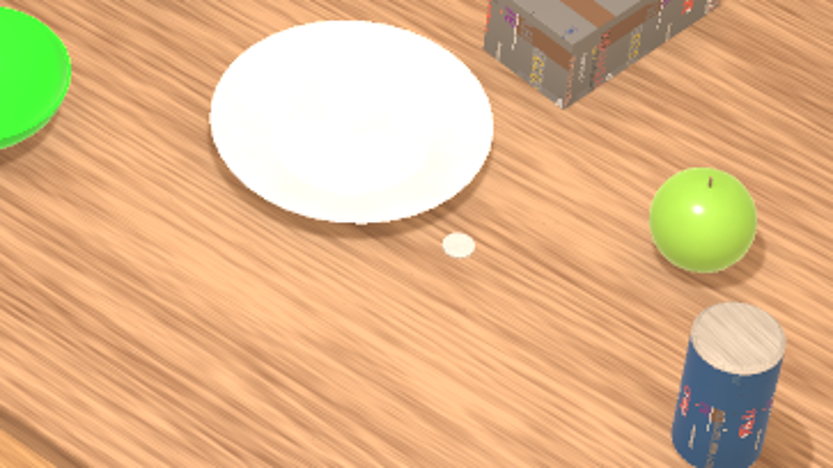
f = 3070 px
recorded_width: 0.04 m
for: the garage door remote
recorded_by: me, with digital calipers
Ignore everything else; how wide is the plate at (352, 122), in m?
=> 0.22 m.
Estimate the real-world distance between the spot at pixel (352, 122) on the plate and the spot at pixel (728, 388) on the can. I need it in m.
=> 0.44 m.
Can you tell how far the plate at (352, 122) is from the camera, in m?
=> 2.46 m.
